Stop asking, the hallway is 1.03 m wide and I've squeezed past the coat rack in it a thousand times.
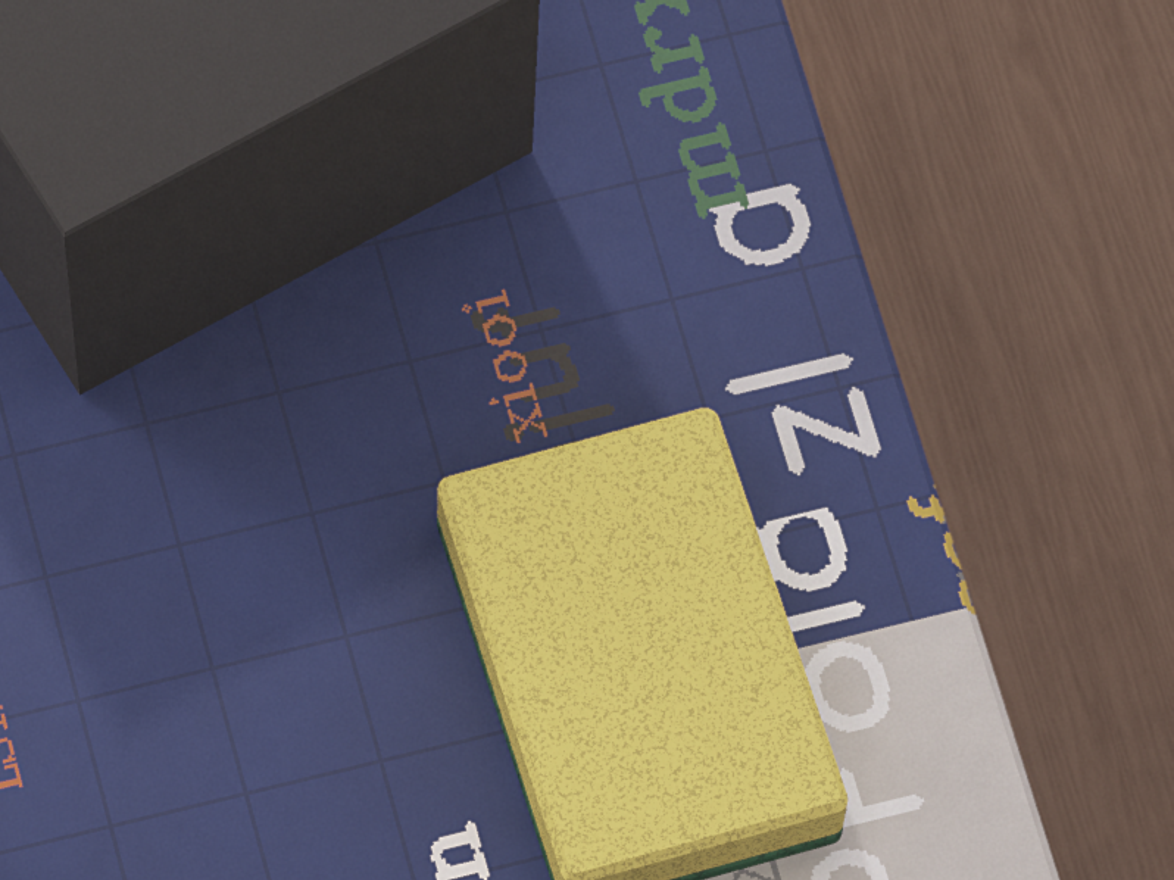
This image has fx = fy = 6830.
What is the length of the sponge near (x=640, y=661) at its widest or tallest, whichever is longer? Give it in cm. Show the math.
Depth ≈ 162.7 cm
Opposite edges: (572, 443), (712, 877)
Apparent size = sqrt((712 - 572)^2 + (877 - 443)^2) = 456 px
True size = depth * apparent size / focal length = 162.7 * 456 / 6830 = 10.9 cm
